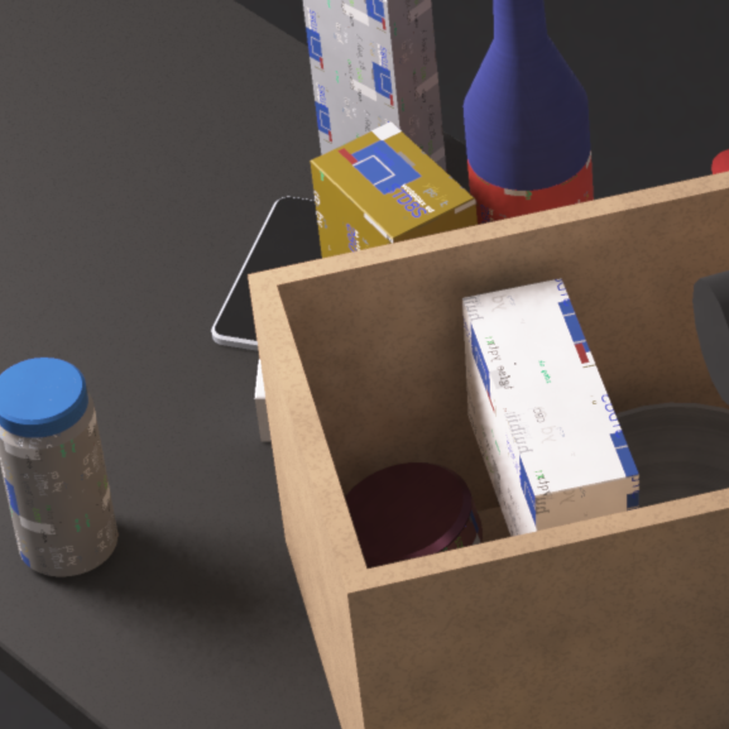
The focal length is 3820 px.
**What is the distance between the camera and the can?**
7.3 ft

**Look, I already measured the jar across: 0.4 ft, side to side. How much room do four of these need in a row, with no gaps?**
1.6 ft

